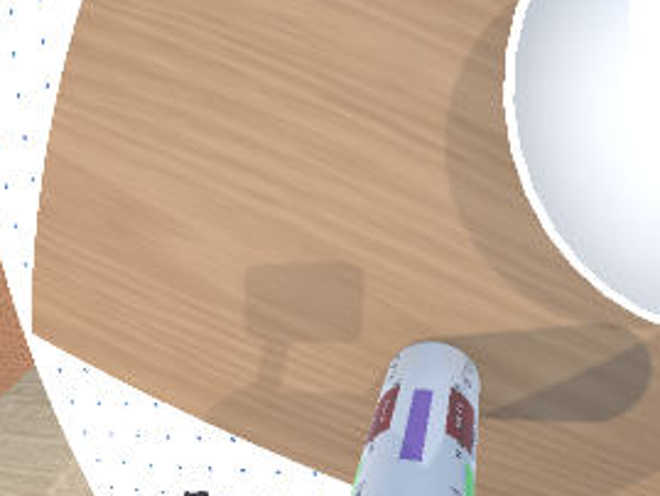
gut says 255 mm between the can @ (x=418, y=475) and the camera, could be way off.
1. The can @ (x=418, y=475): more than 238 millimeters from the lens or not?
No.
